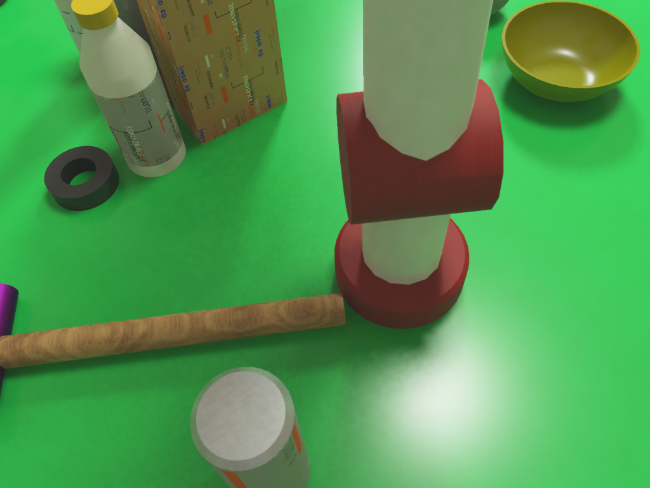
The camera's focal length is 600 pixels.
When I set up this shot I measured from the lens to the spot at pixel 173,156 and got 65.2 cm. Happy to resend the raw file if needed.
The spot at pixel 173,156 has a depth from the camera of 65.2 cm.
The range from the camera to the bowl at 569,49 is 72.8 cm.
